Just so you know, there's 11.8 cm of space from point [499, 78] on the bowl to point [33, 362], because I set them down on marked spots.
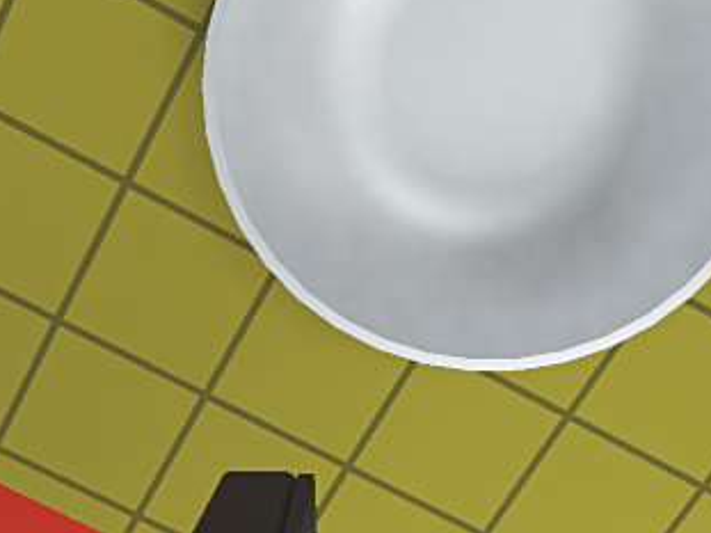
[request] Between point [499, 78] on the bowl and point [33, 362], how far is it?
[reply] 11.8 cm
